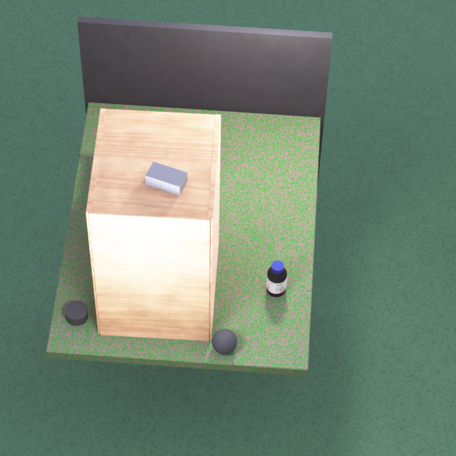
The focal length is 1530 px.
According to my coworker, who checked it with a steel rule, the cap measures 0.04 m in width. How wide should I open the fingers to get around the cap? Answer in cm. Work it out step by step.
Actual span = 4.0 cm, as given
There's nothing to calculate: the width is 4.0 cm.
